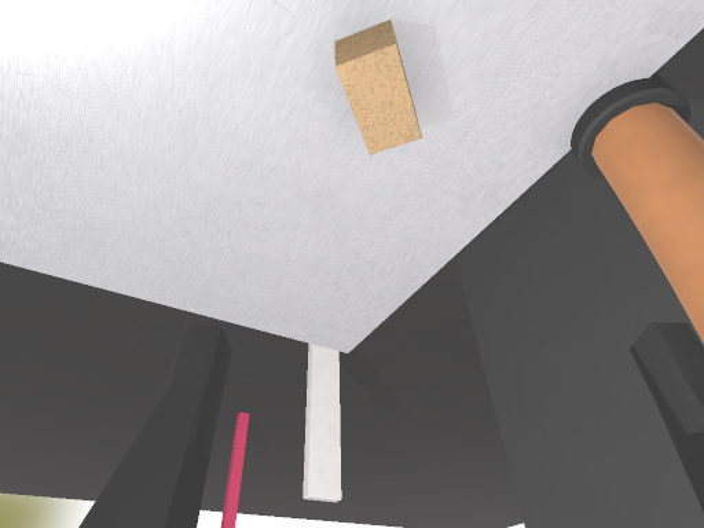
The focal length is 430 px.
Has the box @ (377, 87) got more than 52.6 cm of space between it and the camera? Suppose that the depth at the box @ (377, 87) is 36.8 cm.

No

